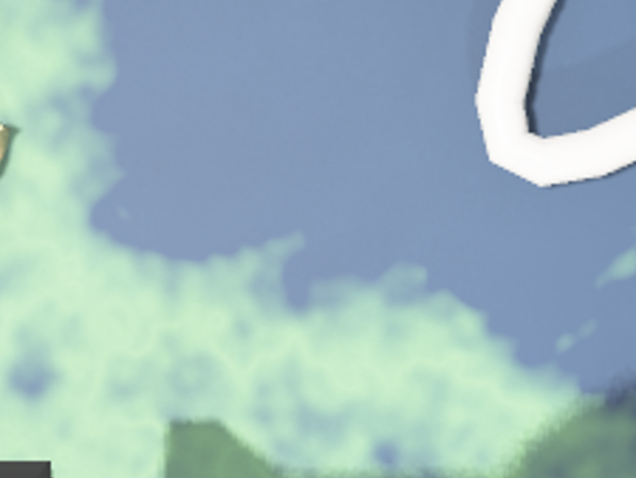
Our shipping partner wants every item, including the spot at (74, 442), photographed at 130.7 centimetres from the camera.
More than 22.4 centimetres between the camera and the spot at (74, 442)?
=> No
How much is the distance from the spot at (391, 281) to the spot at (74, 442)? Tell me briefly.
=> Close to 5.1 centimetres.
